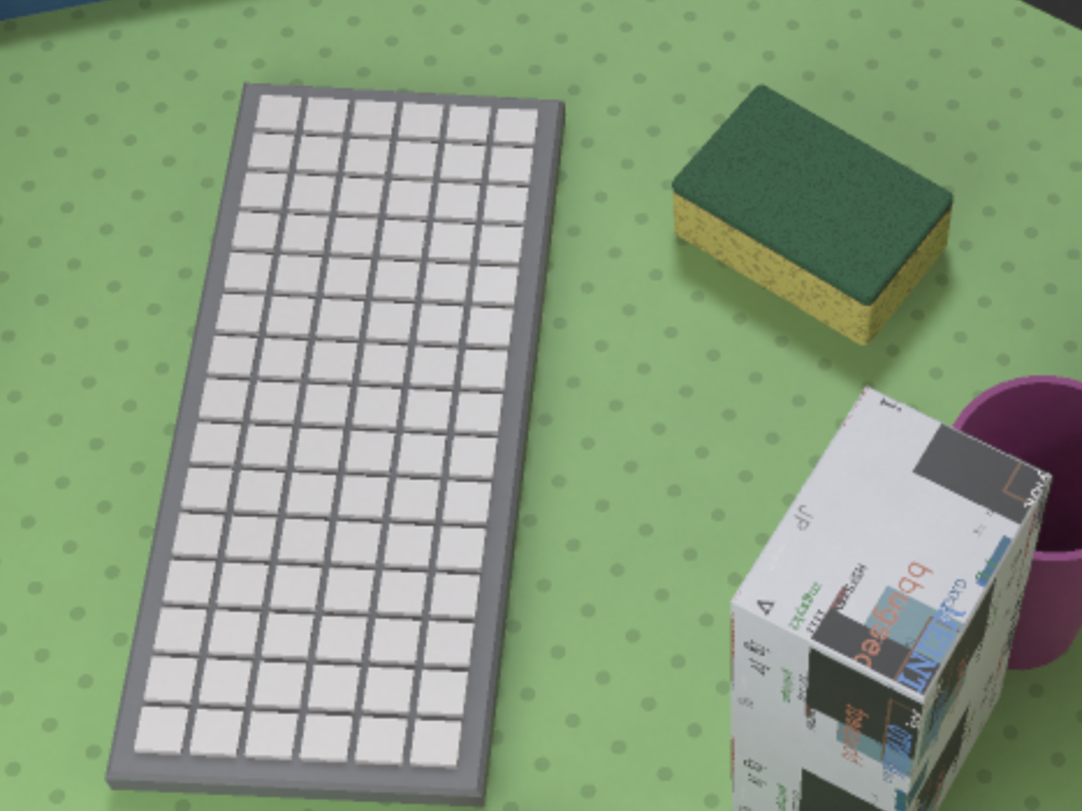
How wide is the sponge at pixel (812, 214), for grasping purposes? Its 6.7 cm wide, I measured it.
6.7 cm.

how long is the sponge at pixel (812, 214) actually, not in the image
9.6 cm.

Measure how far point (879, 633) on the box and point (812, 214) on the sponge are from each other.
26.9 cm.

